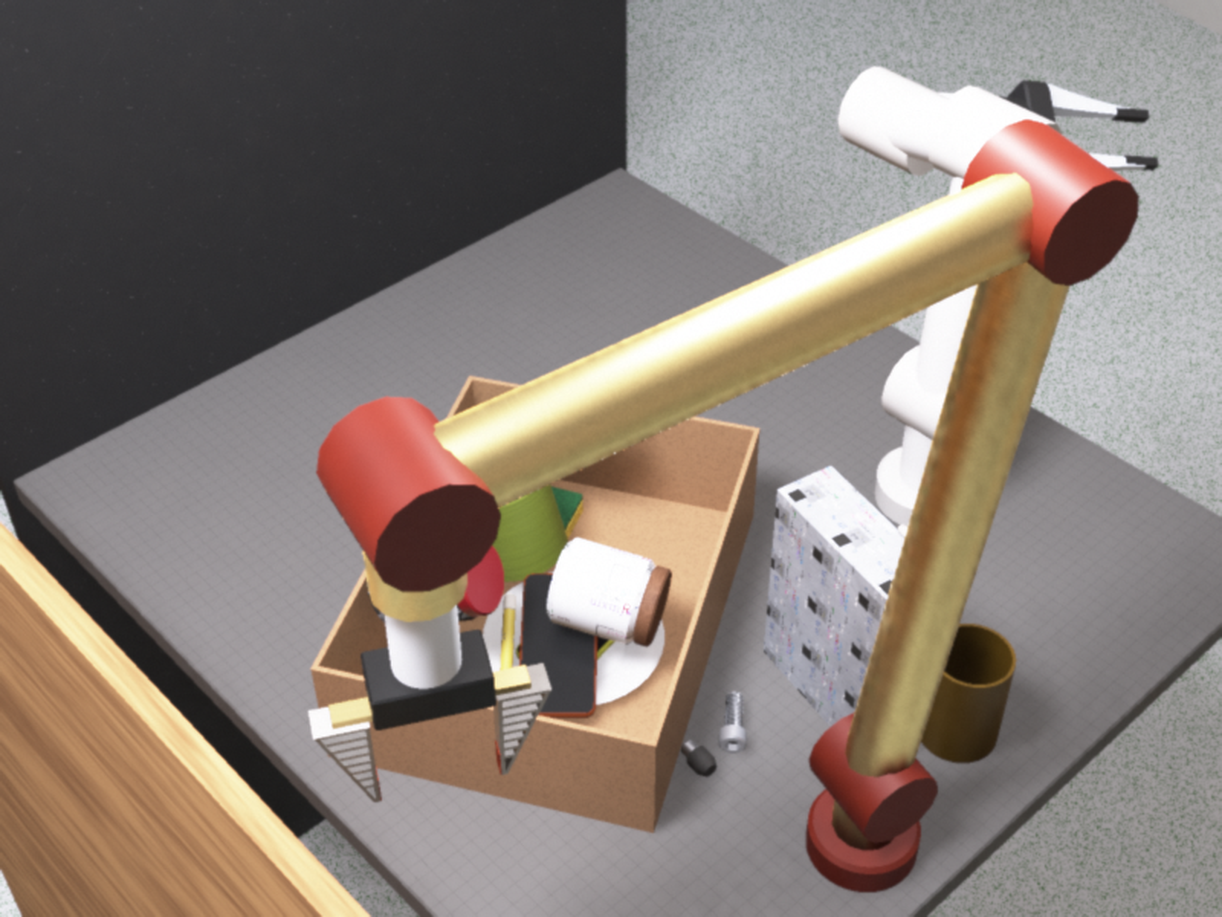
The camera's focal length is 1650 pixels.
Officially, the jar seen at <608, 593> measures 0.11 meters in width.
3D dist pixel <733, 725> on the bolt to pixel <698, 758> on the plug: 0.05 meters
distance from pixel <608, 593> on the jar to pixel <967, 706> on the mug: 0.35 meters
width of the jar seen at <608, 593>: 0.11 meters
